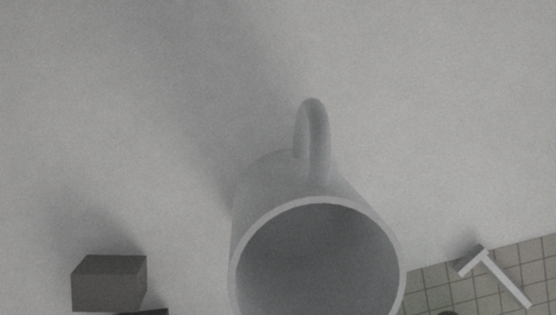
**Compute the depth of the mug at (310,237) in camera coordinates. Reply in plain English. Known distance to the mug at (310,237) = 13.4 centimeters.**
No need to estimate: it's 13.4 centimeters.

